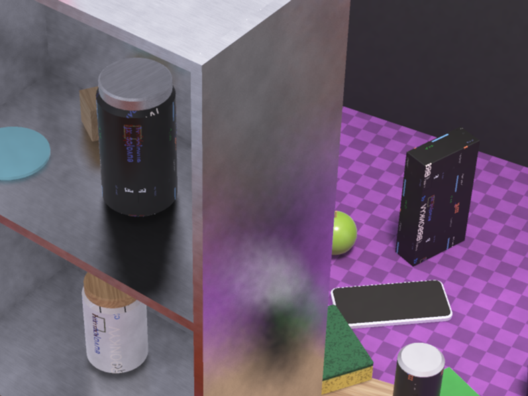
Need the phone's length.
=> 0.14 m.
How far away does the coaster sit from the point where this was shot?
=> 1.64 m.
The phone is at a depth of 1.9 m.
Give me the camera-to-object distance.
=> 1.9 m.
